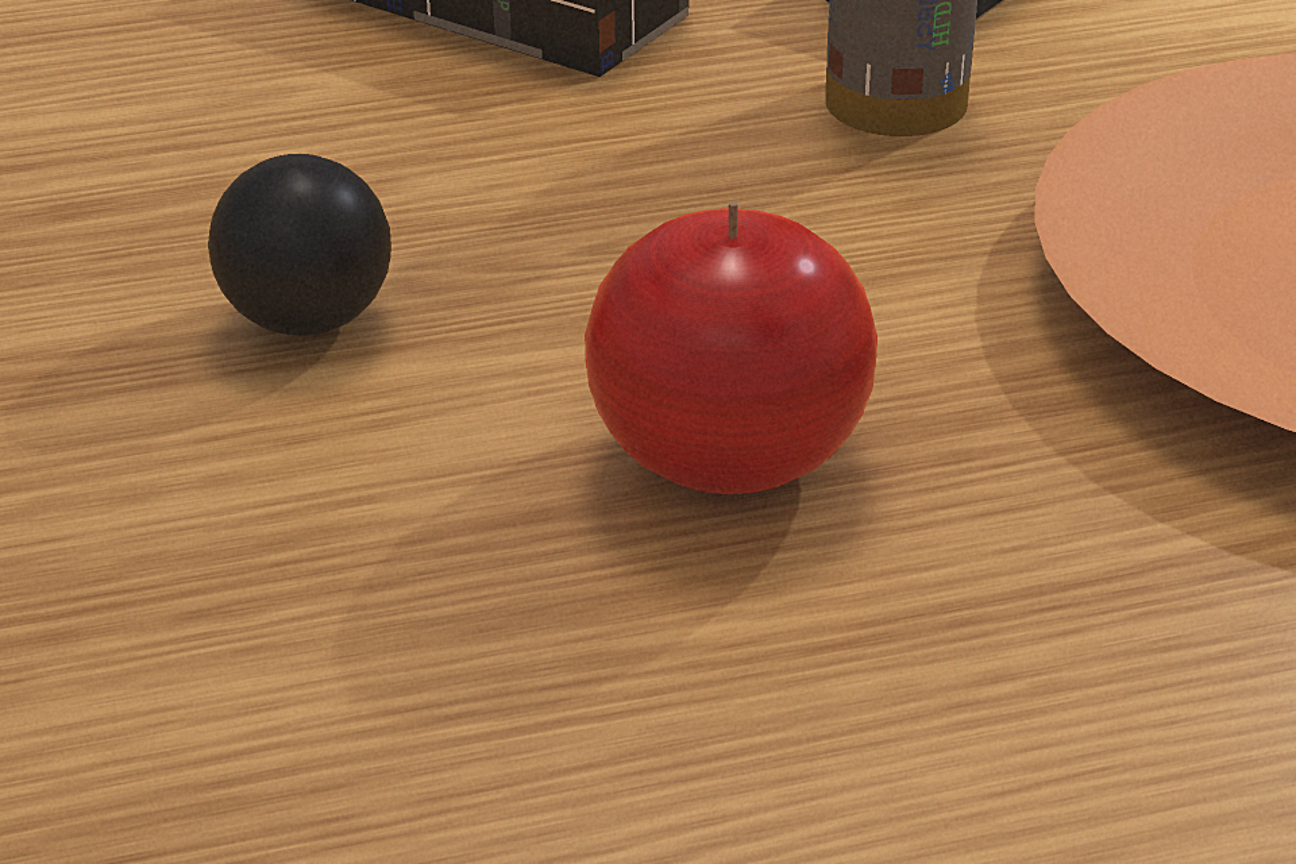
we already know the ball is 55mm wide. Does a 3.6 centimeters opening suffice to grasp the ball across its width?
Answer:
no
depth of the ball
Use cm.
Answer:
65.4
